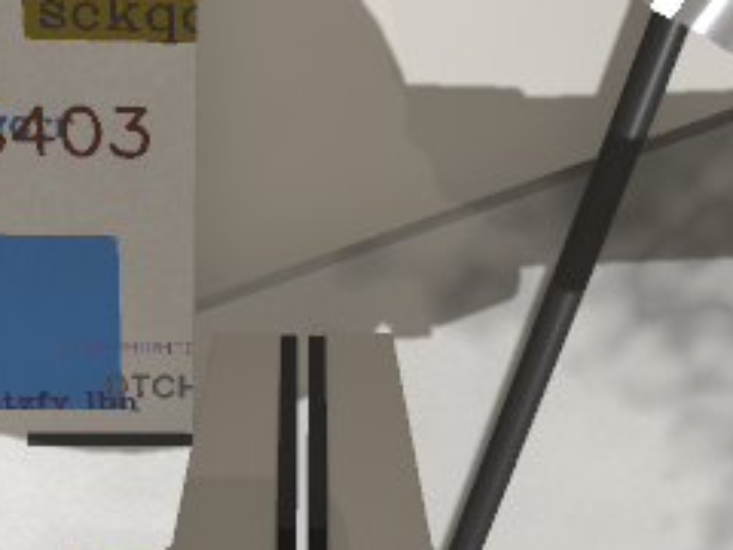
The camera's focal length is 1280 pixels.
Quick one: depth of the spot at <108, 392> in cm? approximately 15 cm
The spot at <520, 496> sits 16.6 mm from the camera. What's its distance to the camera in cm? I think there's been a mix-up: it looks like 16.6 cm, not 16.6 mm.
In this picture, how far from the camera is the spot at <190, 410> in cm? approximately 15.3 cm
